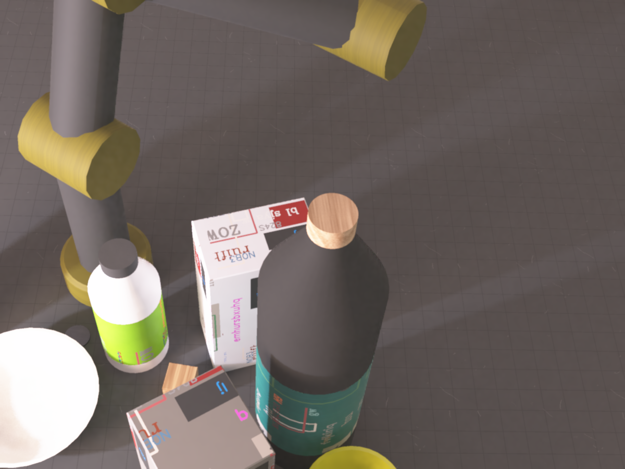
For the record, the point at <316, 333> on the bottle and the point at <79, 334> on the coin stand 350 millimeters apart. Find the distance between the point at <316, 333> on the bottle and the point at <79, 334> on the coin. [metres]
I get 0.35 meters.
